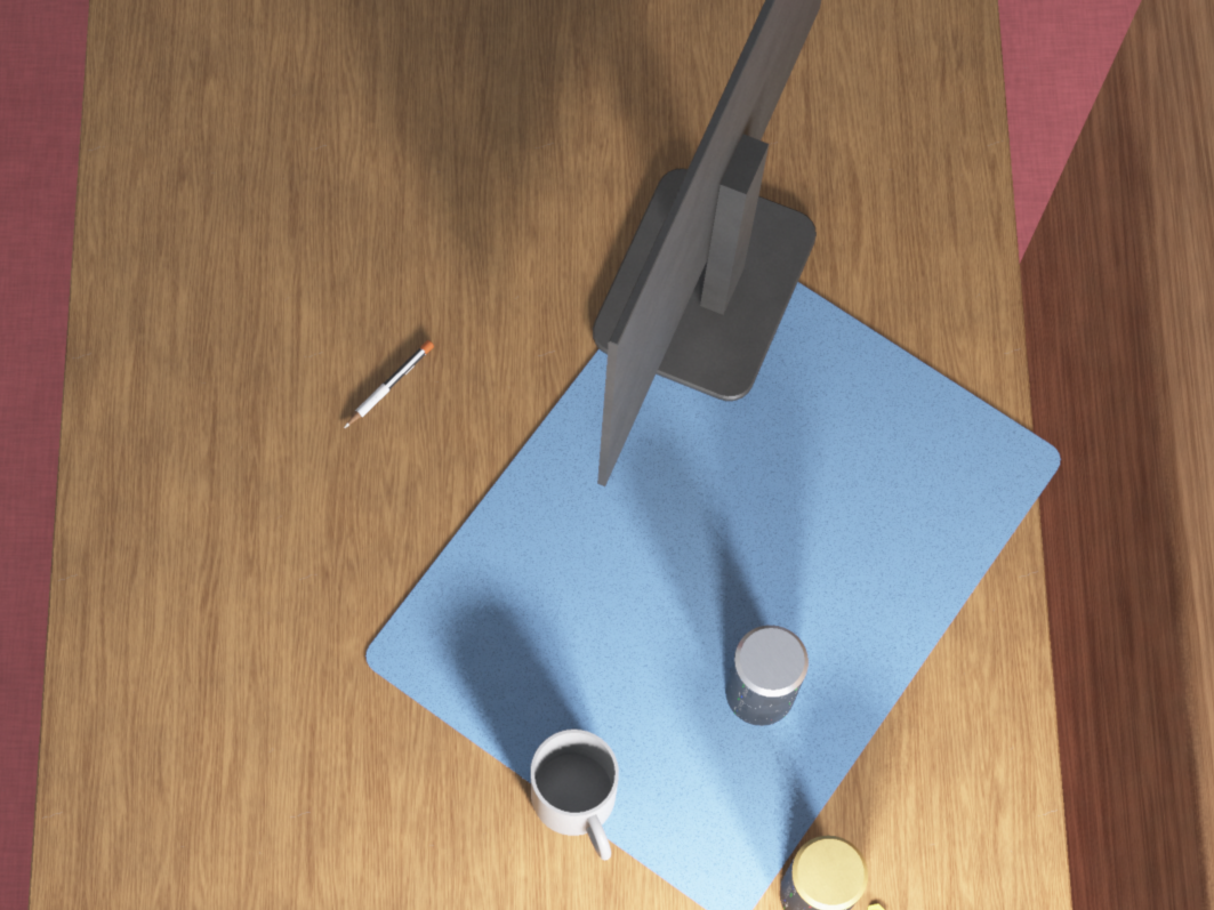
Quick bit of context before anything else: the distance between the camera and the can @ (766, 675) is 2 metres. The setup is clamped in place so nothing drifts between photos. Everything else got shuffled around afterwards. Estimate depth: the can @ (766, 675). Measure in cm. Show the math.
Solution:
Distance ~ 200.0 cm (from the question)
No estimate is needed, so the answer is 200.0 cm.
